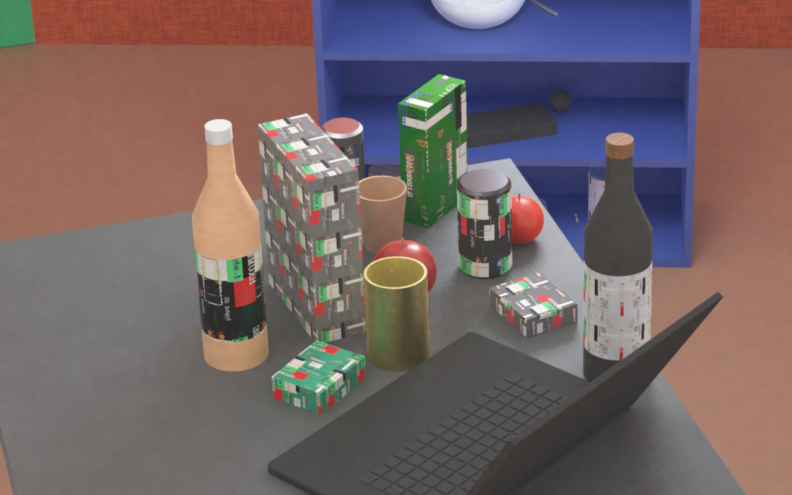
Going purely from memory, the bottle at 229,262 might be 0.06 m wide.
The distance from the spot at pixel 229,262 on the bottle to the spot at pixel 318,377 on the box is 0.17 m.
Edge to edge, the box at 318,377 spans 0.1 m.
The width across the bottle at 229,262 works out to 0.07 m.
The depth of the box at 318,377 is 2.69 m.
